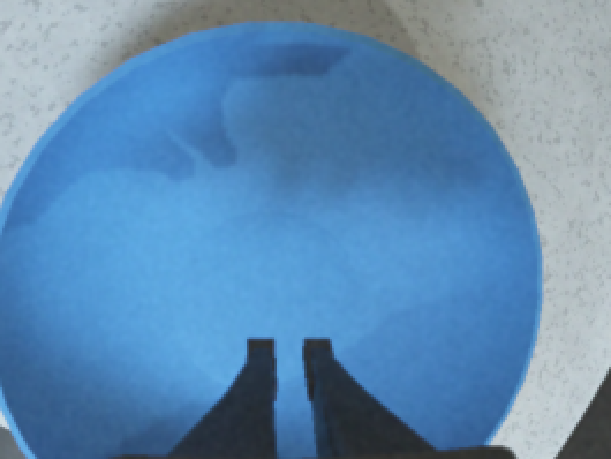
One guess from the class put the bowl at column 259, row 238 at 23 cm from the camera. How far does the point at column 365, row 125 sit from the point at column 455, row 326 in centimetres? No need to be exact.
9 cm.
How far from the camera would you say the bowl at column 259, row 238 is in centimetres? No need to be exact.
17 cm.
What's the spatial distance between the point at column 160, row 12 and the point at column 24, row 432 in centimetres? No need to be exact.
16 cm.
